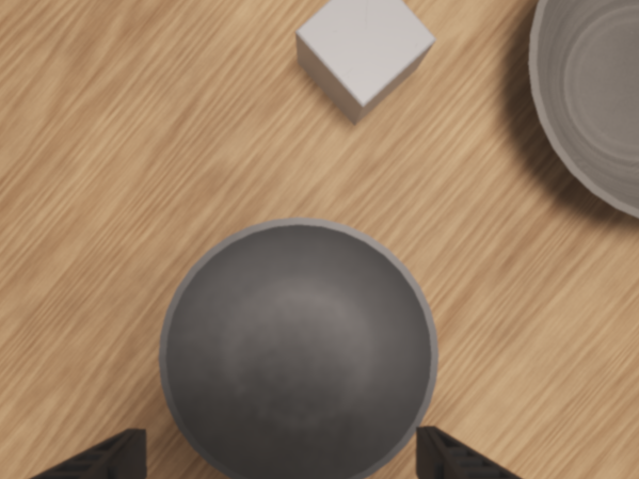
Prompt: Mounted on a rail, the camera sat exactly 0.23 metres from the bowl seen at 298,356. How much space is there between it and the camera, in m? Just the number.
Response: 0.23

